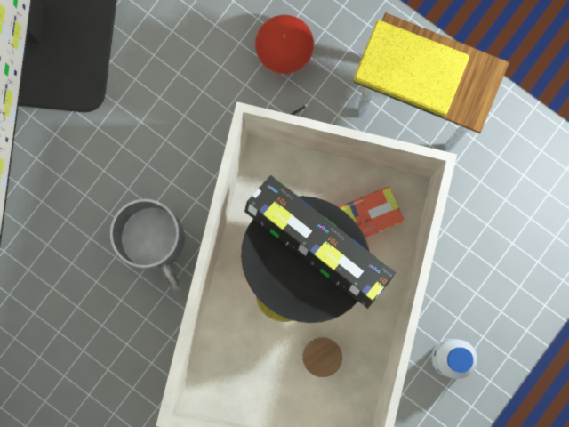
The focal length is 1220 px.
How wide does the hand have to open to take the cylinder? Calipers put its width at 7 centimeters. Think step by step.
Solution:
Physical span ≈ 7.0 cm, as given
Answer: 7.0 cm
